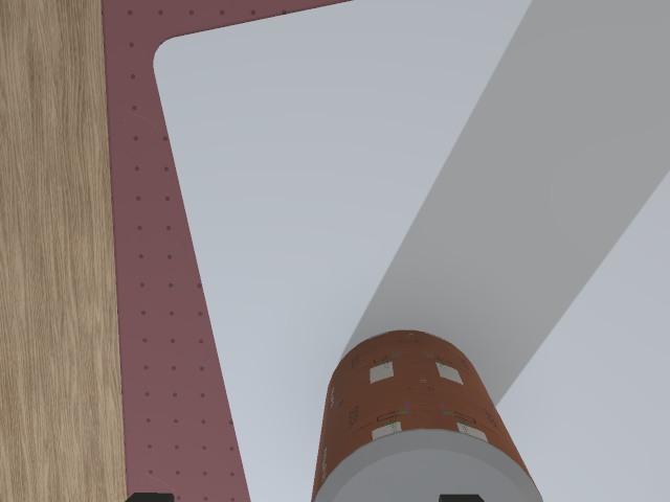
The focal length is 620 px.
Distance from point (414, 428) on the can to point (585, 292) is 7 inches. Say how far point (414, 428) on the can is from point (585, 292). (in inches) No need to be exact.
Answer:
7
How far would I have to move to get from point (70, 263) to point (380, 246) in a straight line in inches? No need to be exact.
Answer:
46
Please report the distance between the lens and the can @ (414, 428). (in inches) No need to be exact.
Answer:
9
